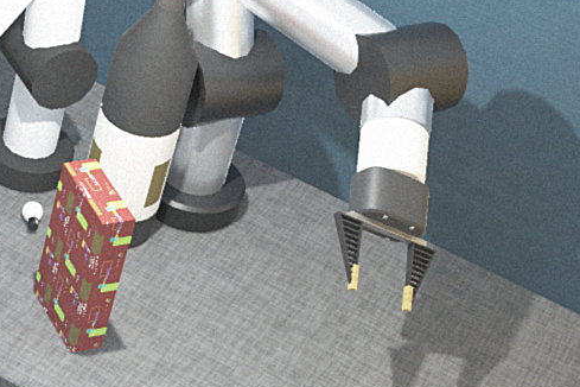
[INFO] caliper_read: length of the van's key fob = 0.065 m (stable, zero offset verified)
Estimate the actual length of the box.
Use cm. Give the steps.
Distance from the camera ≈ 192.0 cm
Opposite edges: (64, 342), (104, 172)
Size in the image = √((104 - 64)² + (342 - 172)²) = 175 px
Focal length ≈ 1910 px
Physical size = distance from the camera × size in the image / focal length = 192.0 × 175 / 1910 = 17.6 cm
